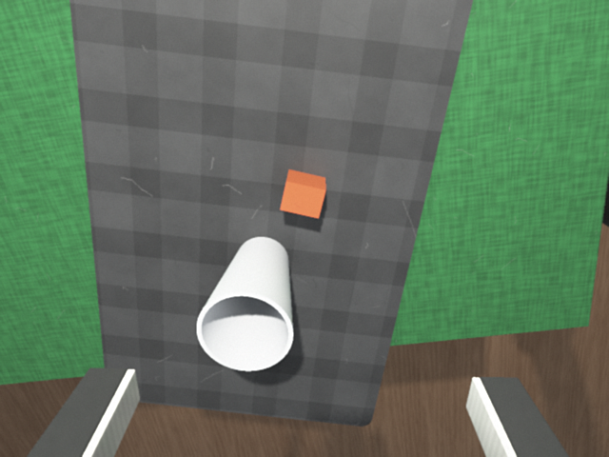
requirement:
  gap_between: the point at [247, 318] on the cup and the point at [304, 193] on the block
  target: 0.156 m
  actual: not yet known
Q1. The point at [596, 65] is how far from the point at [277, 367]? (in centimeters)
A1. 38.2 cm.

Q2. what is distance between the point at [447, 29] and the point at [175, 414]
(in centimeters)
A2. 180 cm.

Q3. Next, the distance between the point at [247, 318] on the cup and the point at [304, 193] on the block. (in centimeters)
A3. 11.3 cm.

